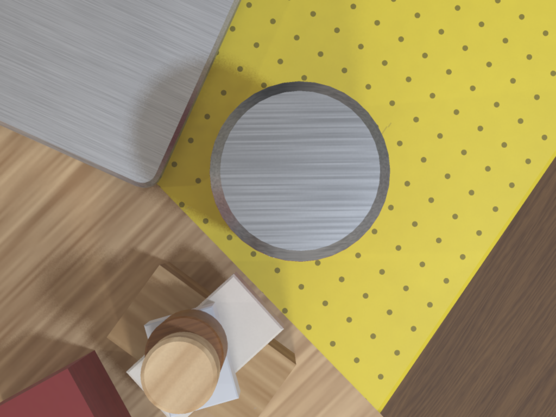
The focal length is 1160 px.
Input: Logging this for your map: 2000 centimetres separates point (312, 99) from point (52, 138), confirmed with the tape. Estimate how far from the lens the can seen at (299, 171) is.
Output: Approx. 42.2 centimetres
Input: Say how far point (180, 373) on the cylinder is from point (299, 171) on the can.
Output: Approx. 8.5 centimetres
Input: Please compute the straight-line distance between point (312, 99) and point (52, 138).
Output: It looks closer to 15.9 centimetres, so I'd double-check that 2000 centimetres.
